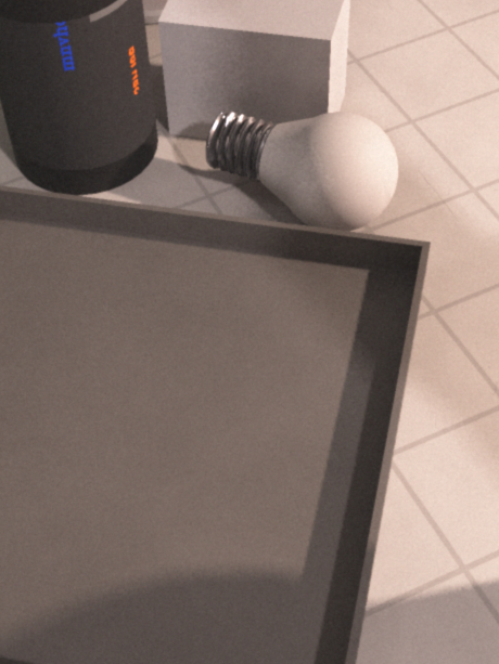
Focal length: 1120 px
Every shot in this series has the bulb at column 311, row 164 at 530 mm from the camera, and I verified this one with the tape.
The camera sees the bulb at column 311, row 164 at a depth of 530 mm.
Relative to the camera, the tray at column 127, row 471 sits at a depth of 476 mm.
